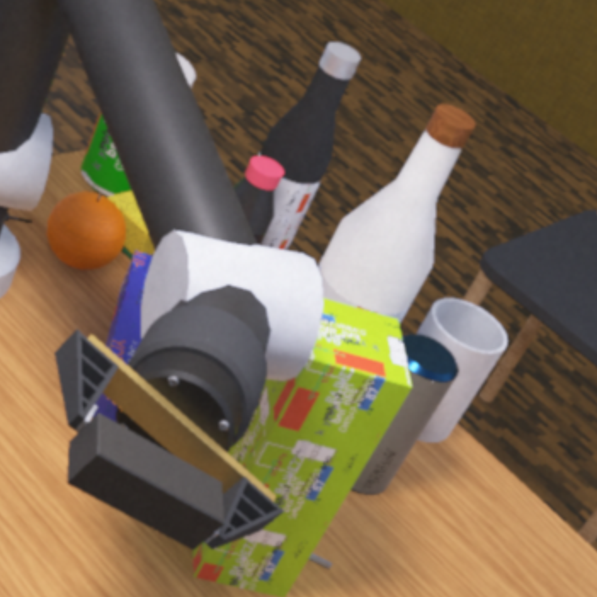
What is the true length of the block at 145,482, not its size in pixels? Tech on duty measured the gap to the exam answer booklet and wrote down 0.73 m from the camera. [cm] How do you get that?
Distance from the camera ≈ 65.6 cm
Edge pixels: (70, 441), (221, 525)
Size in the image = √((221 - 70)² + (525 - 441)²) = 173 px
Focal length ≈ 1400 px
Actual size = distance from the camera · size in the image / focal length = 65.6 · 173 / 1400 = 8.1 cm
